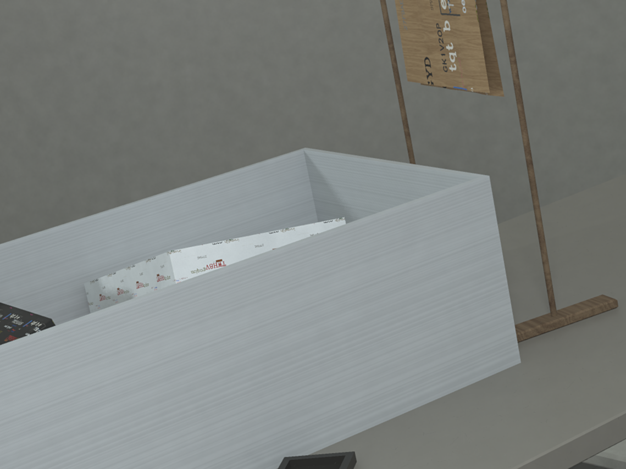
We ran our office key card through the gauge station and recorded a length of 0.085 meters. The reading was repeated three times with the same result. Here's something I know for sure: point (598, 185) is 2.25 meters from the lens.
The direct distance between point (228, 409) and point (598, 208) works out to 0.9 meters.
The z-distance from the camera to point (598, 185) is 2.25 meters.
